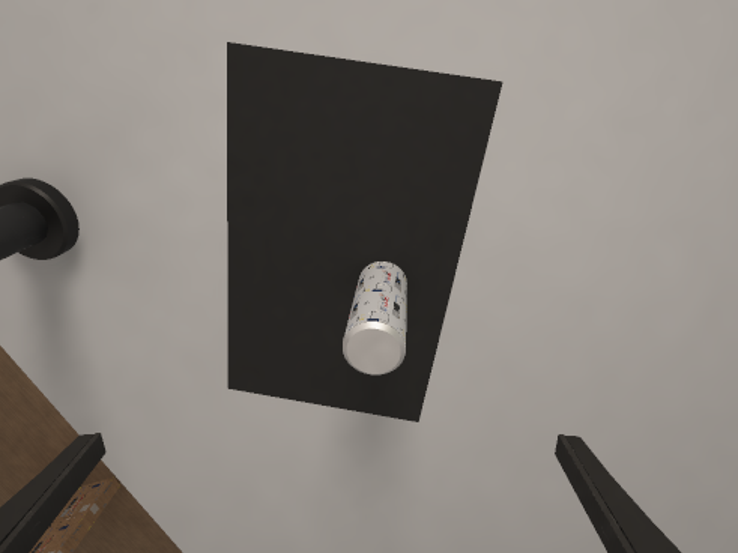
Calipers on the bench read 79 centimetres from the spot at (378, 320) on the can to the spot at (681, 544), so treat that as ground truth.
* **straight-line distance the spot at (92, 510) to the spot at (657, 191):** 302.1 centimetres
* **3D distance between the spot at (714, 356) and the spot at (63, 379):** 106.2 centimetres
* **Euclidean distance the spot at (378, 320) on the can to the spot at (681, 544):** 79 centimetres
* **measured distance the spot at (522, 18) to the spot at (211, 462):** 86.9 centimetres
